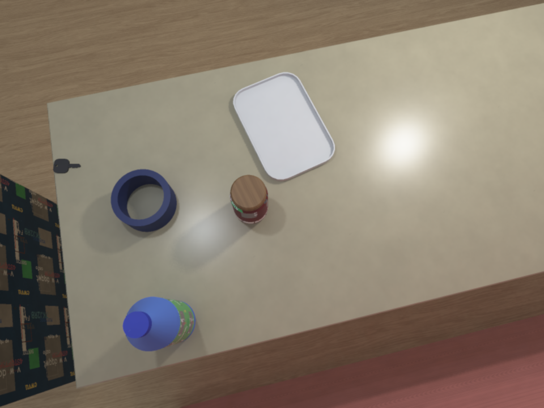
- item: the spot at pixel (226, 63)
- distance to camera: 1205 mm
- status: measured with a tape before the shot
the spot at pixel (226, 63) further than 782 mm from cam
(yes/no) Yes
